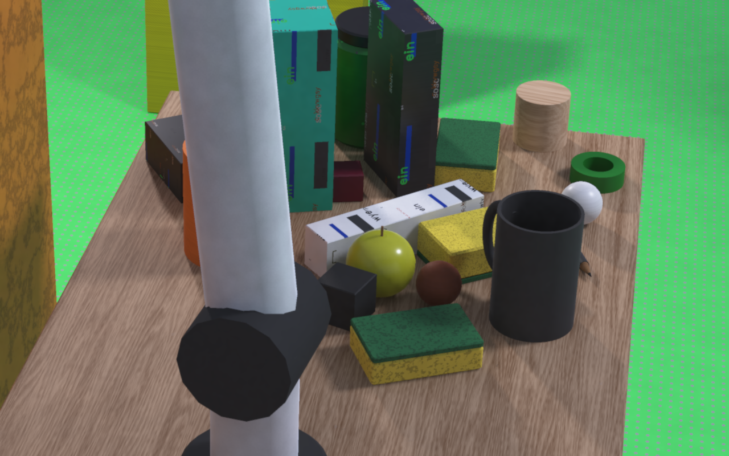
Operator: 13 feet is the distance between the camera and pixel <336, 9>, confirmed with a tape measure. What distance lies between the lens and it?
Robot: 13 feet.
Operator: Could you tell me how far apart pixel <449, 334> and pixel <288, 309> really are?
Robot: 1 foot.
